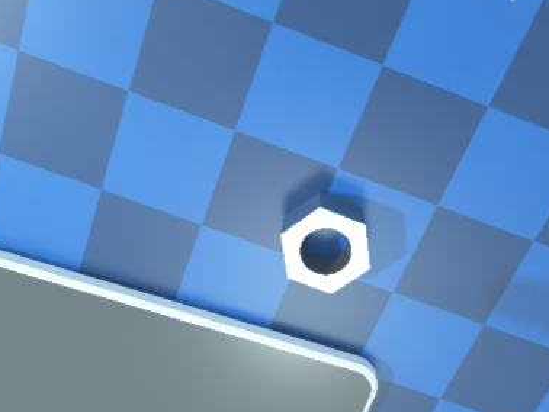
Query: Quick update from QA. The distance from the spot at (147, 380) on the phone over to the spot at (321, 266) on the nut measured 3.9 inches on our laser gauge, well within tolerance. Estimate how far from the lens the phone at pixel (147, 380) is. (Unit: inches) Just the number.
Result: 13
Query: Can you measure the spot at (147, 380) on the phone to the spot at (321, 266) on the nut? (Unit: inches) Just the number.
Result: 3.9
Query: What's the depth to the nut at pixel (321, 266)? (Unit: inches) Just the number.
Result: 11.9
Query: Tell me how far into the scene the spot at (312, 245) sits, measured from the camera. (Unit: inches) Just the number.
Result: 12.2
